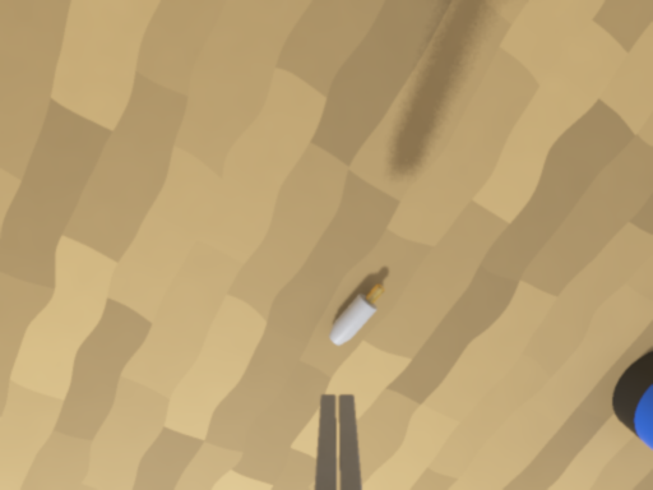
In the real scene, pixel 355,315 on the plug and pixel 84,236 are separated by 5.7 inches, point to point.
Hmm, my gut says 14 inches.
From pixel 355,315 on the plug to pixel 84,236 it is 5.7 inches.
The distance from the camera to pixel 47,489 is 8.1 inches.
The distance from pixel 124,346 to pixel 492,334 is 8.4 inches.
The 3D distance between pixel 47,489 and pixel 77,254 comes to 6.5 inches.
